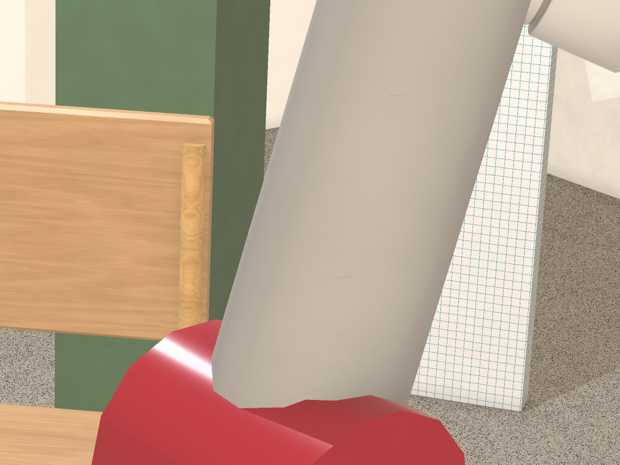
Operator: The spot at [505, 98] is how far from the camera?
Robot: Roughly 347.2 cm
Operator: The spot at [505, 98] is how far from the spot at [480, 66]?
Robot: Roughly 271.8 cm
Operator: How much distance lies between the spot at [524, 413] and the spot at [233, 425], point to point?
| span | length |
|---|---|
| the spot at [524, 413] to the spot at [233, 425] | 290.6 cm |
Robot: 290.6 cm
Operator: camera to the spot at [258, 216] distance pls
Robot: Roughly 80.1 cm
